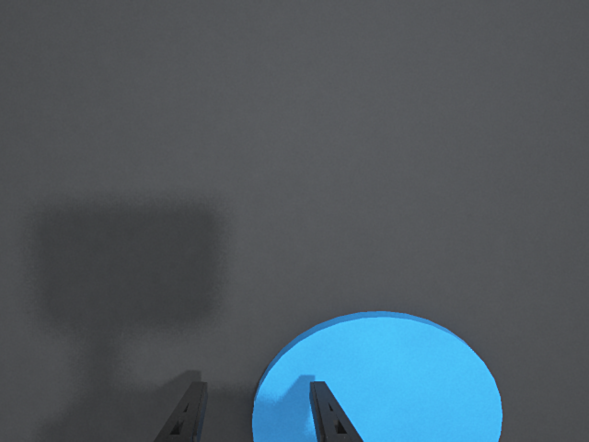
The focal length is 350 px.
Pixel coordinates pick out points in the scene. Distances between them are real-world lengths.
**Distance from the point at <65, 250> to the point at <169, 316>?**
4.2 centimetres

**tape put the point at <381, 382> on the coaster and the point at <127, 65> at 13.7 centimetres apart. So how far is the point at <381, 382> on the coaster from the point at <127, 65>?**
13.7 centimetres

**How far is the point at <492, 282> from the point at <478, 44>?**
7.6 centimetres

